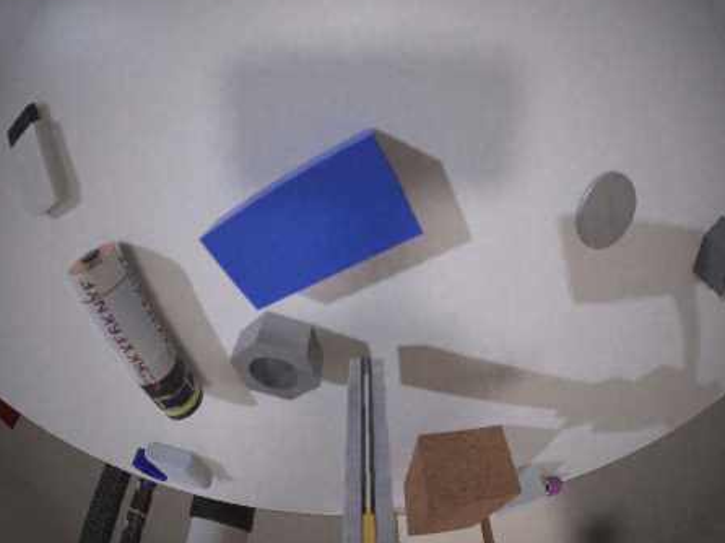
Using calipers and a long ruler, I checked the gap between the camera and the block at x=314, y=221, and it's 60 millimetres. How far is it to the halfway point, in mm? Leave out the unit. 30
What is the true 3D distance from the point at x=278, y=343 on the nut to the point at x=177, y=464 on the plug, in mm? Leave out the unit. 163
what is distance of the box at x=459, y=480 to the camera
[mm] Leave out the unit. 110
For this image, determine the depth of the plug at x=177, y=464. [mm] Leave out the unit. 150
